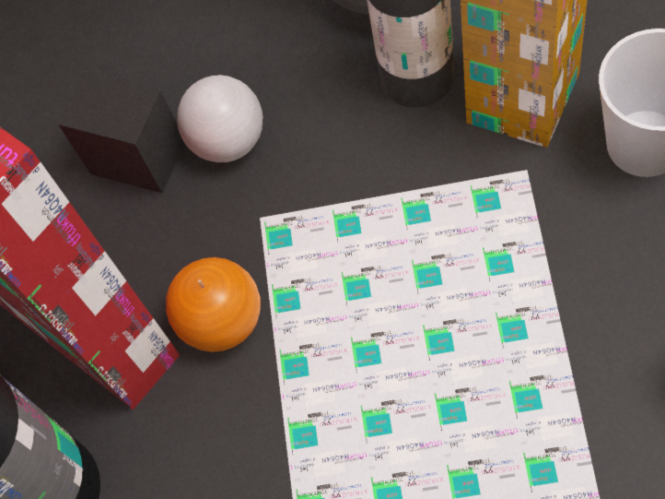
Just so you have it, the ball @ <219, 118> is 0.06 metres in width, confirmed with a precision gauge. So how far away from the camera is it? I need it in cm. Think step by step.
Real span ≈ 6.0 cm (given)
Edge pixels: (177, 118), (262, 118)
Apparent span = 262 - 177 = 85 px
Focal length ≈ 1150 px
Distance from the camera = focal length × real span / apparent span = 1150 × 6.0 / 85 = 81.2 cm
